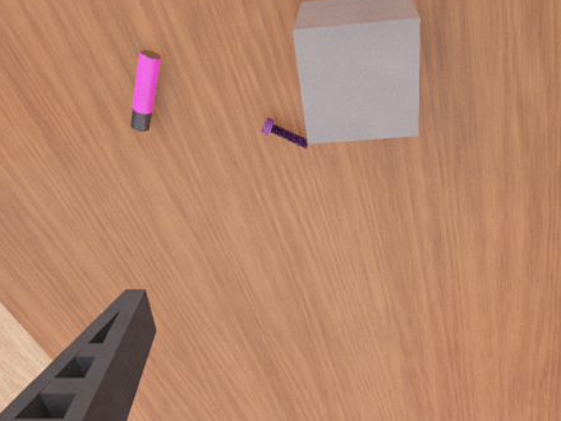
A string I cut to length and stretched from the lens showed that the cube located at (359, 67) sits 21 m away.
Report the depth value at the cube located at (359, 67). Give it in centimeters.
I think there's been a mix-up: it looks like 20.9 cm, not 21 m.
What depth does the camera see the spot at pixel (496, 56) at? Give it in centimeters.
About 24.8 cm
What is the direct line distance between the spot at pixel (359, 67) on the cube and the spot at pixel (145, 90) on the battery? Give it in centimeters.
About 12.3 cm
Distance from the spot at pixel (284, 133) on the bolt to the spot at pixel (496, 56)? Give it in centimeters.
About 12 cm
